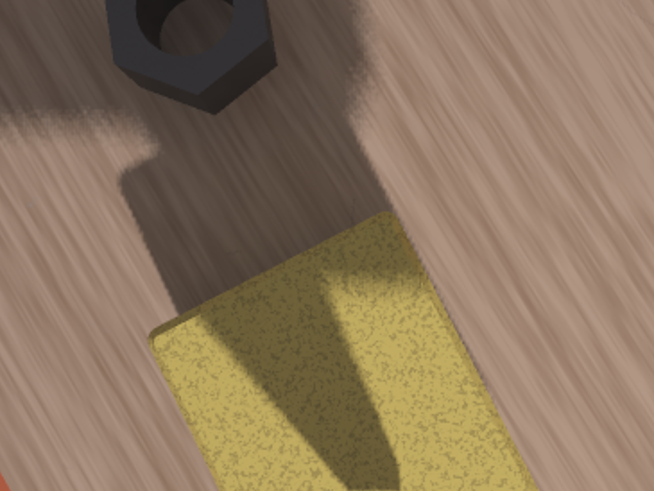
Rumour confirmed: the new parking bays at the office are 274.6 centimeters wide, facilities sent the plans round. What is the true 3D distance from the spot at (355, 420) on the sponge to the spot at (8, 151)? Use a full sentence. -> Between the spot at (355, 420) on the sponge and the spot at (8, 151), the distance is 12.1 centimeters.
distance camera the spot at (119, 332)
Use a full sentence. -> The spot at (119, 332) sits 17.6 centimeters from the camera.
